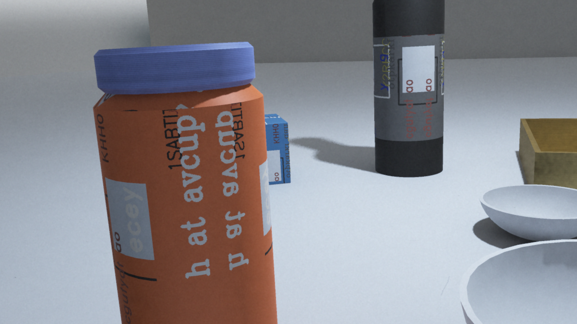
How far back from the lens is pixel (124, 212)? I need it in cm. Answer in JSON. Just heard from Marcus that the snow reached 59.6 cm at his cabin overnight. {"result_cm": 18.4}
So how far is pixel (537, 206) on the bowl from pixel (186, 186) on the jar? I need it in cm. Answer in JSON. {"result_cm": 34.6}
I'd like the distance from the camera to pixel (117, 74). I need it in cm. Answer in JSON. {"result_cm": 17.5}
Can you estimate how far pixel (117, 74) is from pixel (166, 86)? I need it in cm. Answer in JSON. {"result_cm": 1.8}
